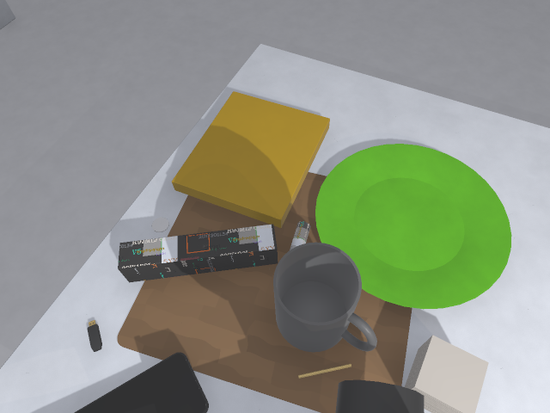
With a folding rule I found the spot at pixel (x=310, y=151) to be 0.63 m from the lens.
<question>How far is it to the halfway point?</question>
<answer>That would be 0.315 m.</answer>
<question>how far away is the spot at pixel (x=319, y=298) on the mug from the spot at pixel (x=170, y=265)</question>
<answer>I get 0.192 m.</answer>
